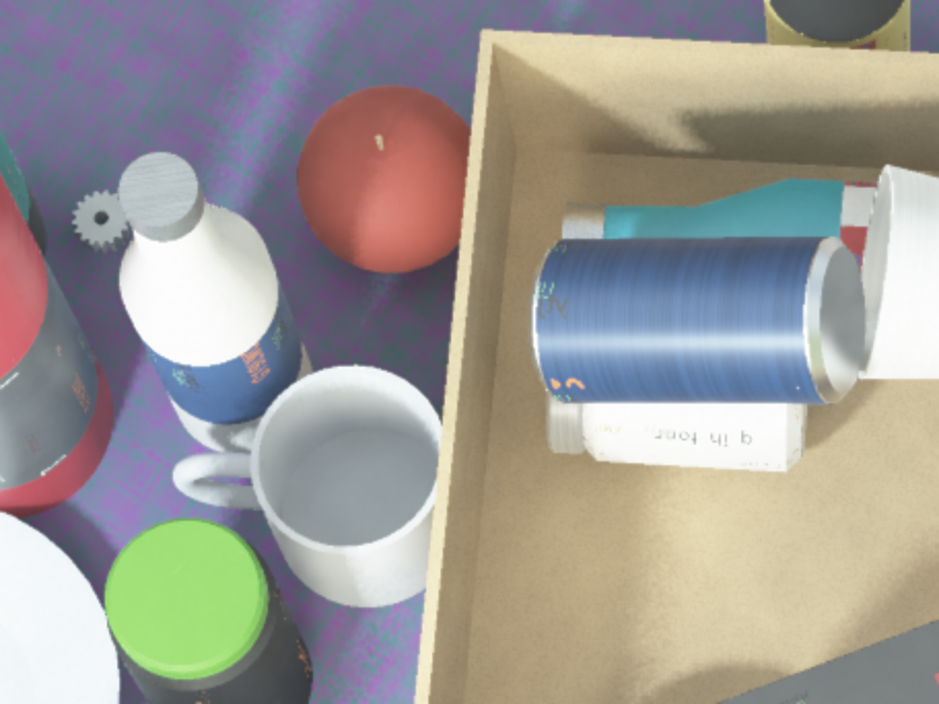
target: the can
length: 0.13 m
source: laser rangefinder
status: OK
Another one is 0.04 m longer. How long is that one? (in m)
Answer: Going by the figure you gave, it's 0.17 m.
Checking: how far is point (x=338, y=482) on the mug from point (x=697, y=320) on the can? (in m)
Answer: It comes to 0.21 m.
